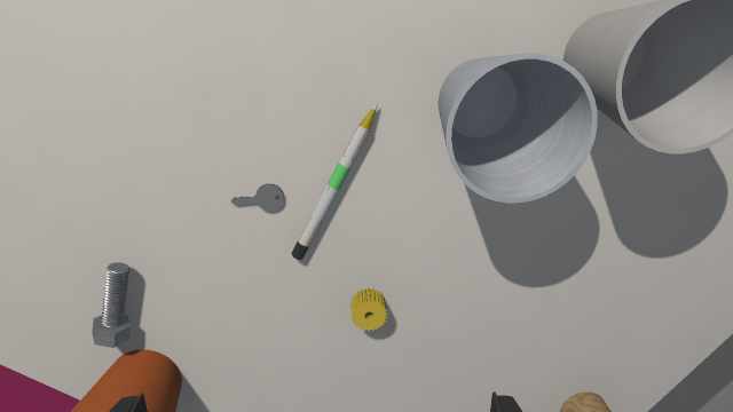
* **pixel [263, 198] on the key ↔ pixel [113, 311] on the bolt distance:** 0.148 m.
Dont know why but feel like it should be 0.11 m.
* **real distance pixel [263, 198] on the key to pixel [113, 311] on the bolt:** 0.148 m.
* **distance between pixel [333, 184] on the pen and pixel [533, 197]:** 0.146 m.
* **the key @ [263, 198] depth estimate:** 0.392 m.
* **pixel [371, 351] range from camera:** 0.452 m.
